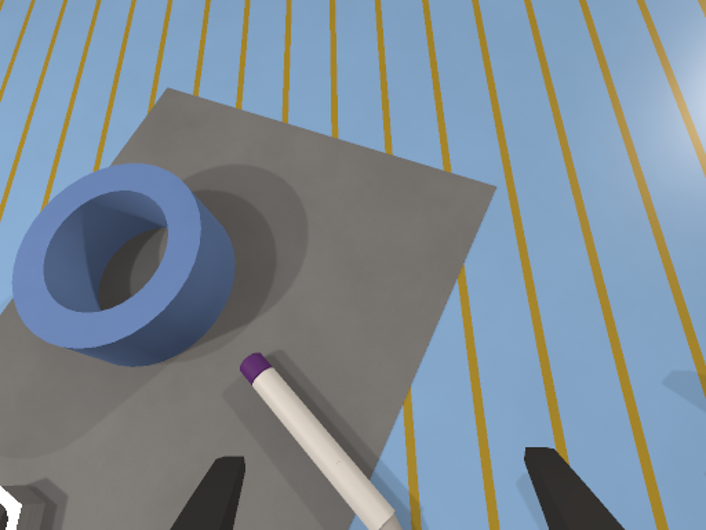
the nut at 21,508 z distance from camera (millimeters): 251
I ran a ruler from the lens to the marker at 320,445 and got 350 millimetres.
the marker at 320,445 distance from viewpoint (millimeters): 350
